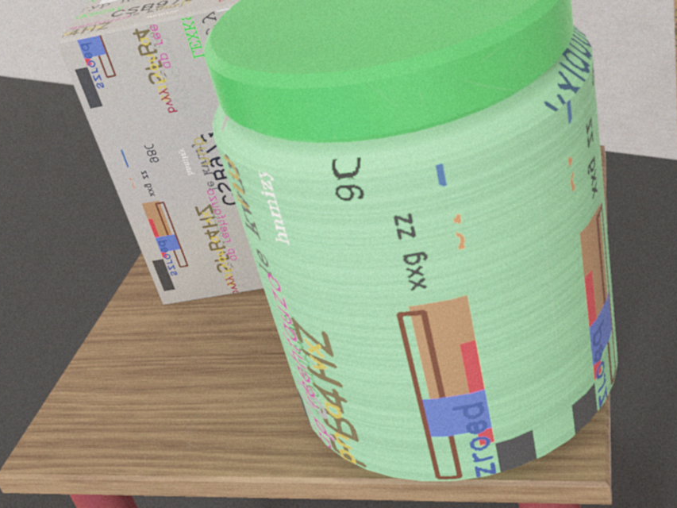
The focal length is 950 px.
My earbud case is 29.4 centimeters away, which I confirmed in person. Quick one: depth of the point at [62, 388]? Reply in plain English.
Depth: 30.4 centimeters.
